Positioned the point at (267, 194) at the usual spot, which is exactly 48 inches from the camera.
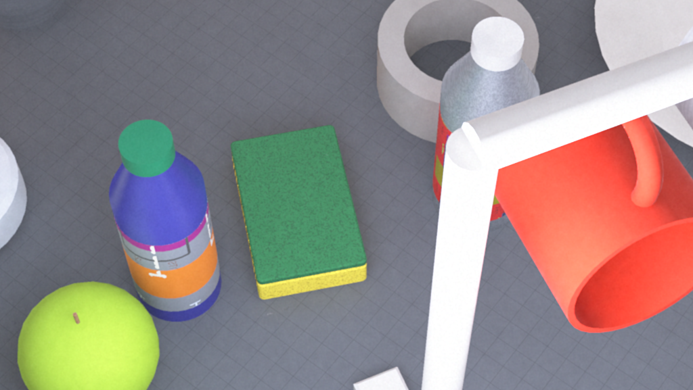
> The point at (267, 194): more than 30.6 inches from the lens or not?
yep
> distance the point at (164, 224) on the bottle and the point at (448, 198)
roughly 16 inches
